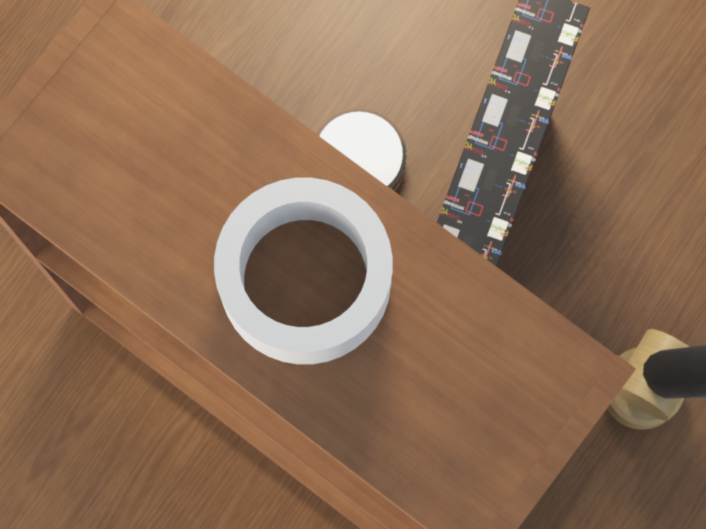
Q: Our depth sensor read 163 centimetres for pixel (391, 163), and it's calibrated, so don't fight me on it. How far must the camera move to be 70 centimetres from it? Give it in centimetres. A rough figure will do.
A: 93
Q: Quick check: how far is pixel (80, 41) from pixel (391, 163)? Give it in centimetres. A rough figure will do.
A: 51
